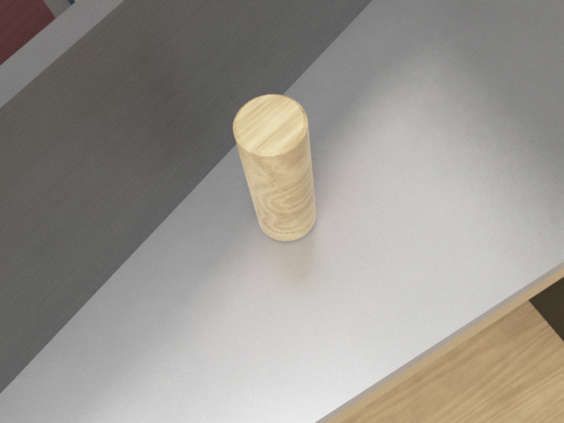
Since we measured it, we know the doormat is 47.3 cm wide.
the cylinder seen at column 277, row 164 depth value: 22.7 cm.
